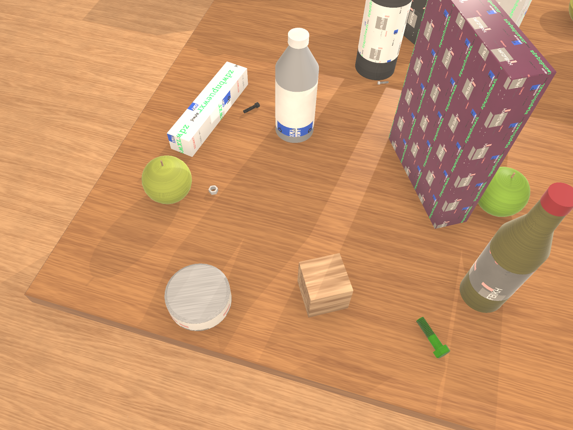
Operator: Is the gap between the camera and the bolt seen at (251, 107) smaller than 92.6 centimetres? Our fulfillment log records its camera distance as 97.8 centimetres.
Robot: Nope.
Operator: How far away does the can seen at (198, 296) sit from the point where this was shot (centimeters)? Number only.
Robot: 71.2
